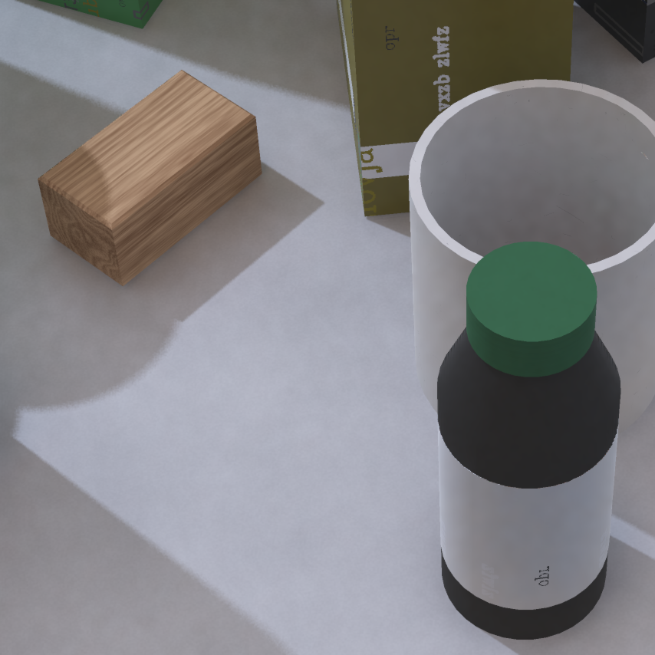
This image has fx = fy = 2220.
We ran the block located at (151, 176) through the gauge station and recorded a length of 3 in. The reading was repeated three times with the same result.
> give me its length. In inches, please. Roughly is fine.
Along its longest axis, the block located at (151, 176) measures 3 in.
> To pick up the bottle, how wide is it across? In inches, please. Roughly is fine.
For the bottle, the width is 2 in.
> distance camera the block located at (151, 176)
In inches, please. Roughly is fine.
The camera sees the block located at (151, 176) at a depth of 29 in.
